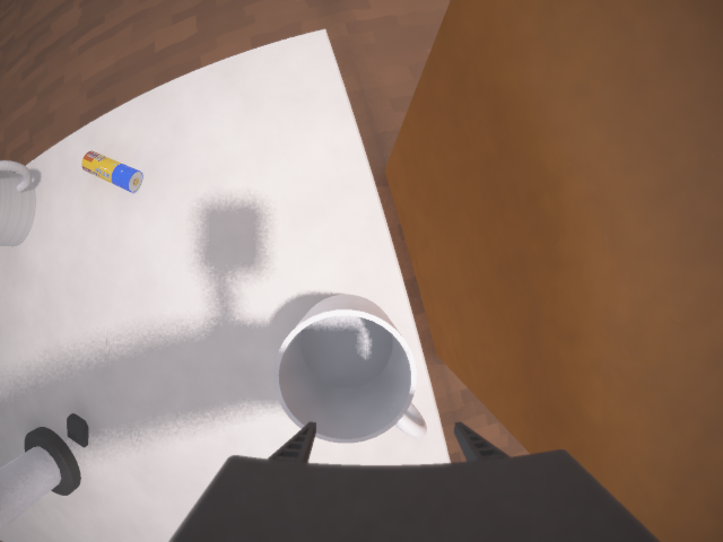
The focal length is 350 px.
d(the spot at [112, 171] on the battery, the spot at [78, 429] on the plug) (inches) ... 11
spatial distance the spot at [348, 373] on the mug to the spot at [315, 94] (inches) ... 9
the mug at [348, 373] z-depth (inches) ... 11
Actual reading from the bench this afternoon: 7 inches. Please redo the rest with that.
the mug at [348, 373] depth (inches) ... 7
